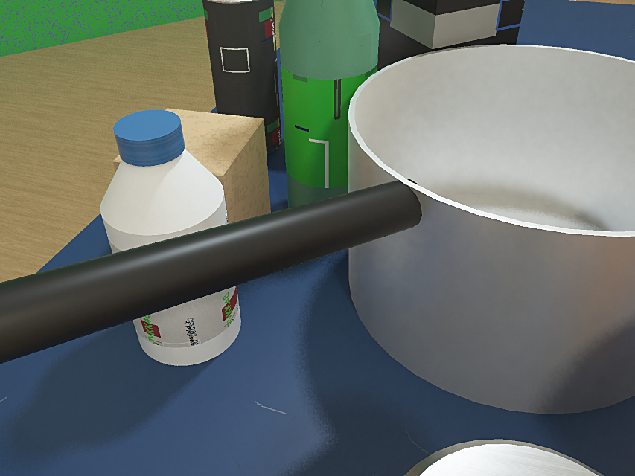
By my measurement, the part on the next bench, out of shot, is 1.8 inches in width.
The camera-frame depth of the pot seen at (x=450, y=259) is 9.9 inches.
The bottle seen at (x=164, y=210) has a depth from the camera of 10.3 inches.
